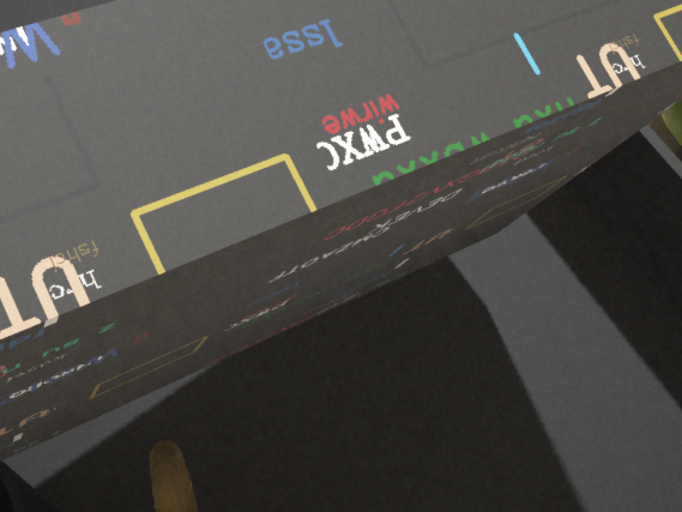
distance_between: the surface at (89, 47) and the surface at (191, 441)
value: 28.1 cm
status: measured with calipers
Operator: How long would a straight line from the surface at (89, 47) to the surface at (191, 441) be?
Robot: 28.1 cm
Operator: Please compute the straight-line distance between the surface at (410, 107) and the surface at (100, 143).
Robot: 7.4 cm
